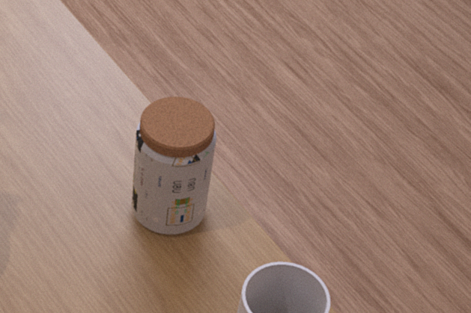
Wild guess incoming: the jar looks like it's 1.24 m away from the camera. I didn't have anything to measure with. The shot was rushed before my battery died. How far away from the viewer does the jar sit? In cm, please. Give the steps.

Real span ≈ 14.9 cm
Endpoints: (164, 233), (181, 97)
Span in the image = sqrt((181 - 164)^2 + (233 - 97)^2) = 137 px
Focal length ≈ 1040 px
Depth = focal length * real span / span in the image = 1040 * 14.9 / 137 = 113.1 cm
